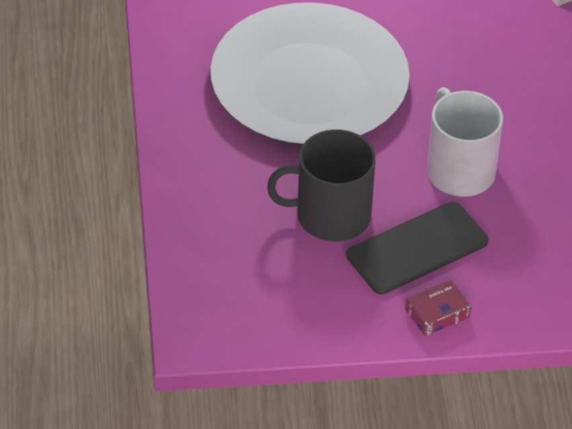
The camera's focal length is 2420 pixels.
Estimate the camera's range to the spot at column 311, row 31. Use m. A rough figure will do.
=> 3.1 m
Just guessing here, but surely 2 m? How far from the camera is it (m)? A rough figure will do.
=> 3.1 m
